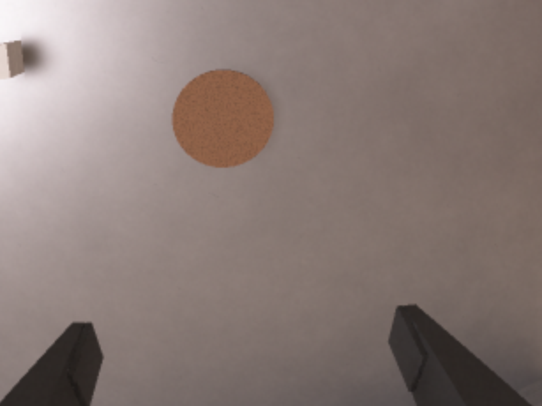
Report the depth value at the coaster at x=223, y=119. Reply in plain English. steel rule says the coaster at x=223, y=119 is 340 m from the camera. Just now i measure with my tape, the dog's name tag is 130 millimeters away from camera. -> Roughly 345 millimeters. The 340 m figure must have the wrong number or unit.
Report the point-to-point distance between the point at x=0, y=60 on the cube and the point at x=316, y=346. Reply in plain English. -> Looks like 452 millimeters.
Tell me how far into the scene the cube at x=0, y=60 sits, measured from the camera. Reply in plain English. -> Somewhere near 270 millimeters.
